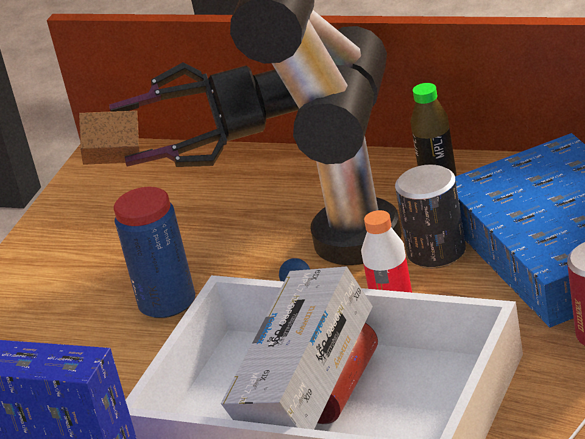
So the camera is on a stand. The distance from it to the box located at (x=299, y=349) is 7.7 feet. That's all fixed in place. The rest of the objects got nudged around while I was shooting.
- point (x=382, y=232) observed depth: 8.3 feet
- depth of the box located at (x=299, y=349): 7.7 feet
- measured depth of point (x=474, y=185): 9 feet
